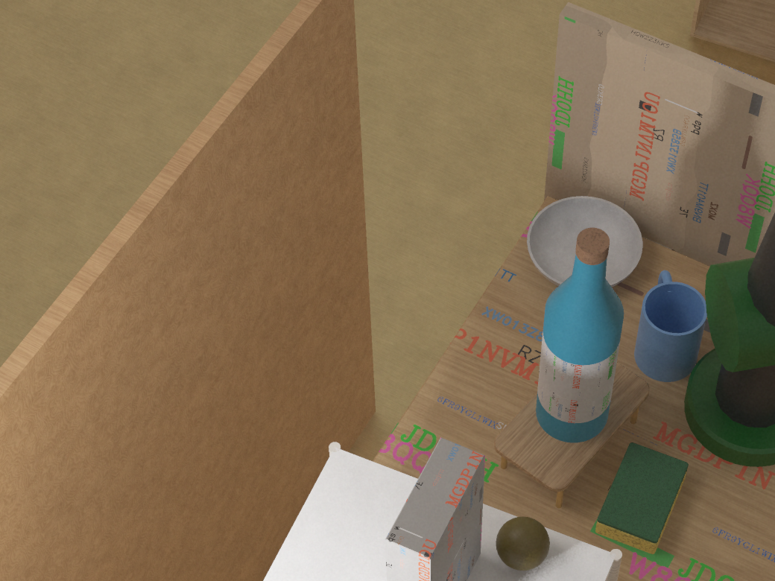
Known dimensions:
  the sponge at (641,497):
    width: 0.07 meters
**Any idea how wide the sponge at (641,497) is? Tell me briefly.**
The answer is 0.07 meters.

